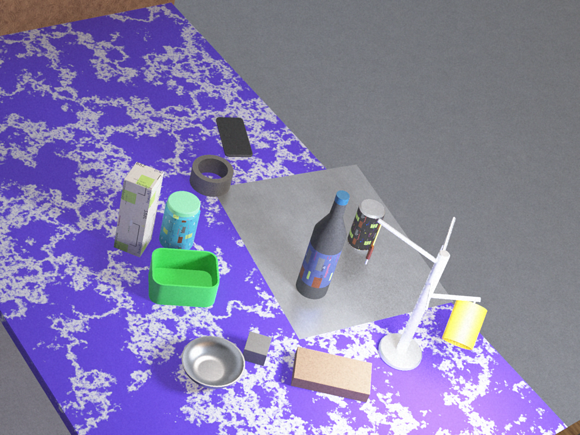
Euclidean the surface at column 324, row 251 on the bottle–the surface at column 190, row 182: 0.47 metres
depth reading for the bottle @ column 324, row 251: 2.42 metres
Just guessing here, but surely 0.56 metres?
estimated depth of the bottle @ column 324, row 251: 2.42 metres
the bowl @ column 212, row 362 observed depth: 2.33 metres
